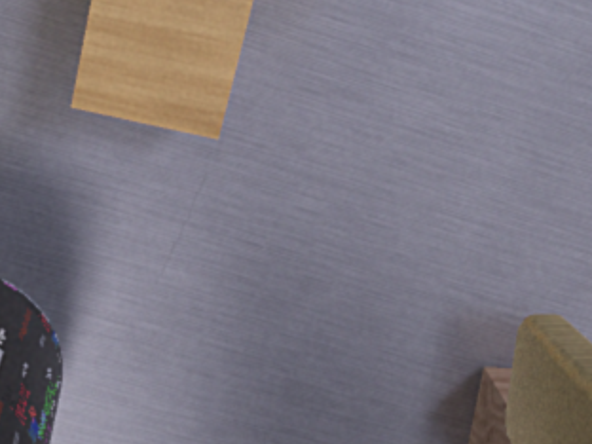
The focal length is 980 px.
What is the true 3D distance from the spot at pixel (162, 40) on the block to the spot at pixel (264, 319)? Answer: around 4 inches
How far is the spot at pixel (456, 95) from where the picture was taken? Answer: around 11 inches
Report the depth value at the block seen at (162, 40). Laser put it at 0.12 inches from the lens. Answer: I think there's been a mix-up: it looks like 9 inches, not 0.12 inches.
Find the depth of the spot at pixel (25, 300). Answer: around 10.9 inches
